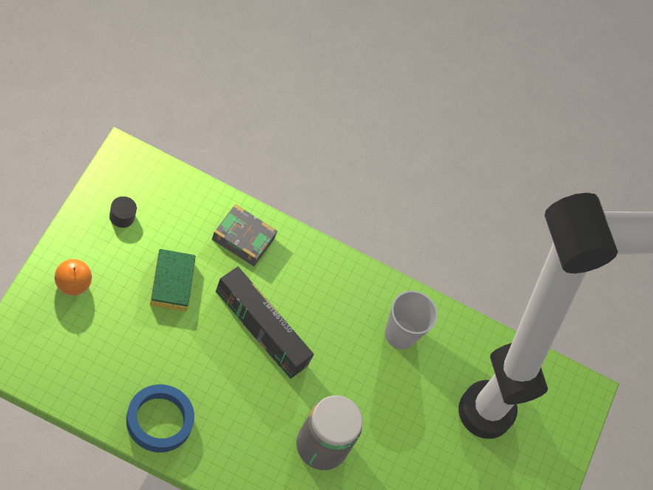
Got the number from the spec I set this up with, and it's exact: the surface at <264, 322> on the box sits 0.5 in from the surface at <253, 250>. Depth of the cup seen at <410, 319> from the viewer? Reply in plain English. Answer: I'd say 8.2 feet.
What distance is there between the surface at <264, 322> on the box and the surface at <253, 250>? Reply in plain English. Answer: Roughly 0.5 feet. The 0.5 in figure must have the wrong number or unit.
